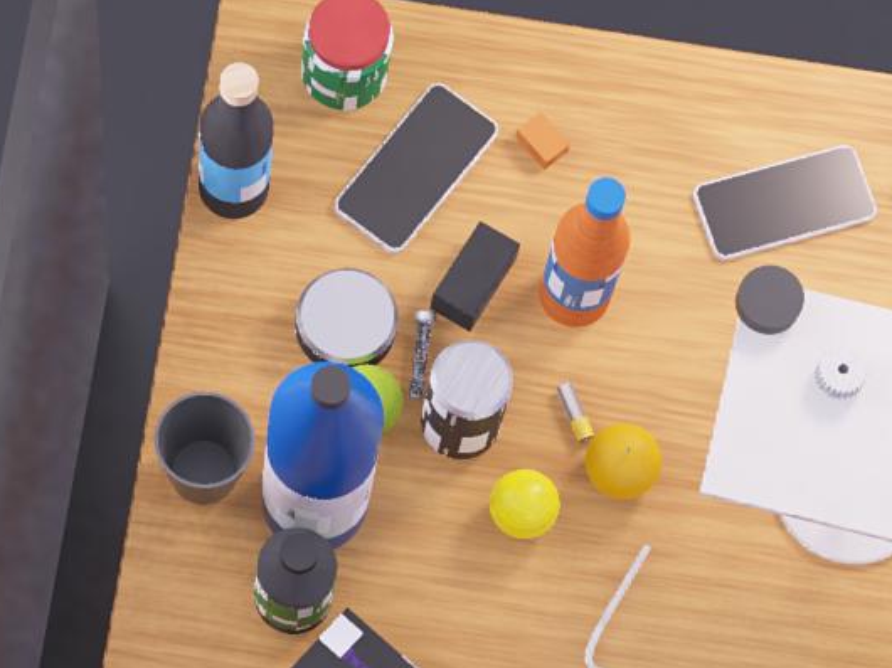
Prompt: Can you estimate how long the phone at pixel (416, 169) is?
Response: 0.15 m

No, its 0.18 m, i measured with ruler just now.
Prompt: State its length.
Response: 0.18 m

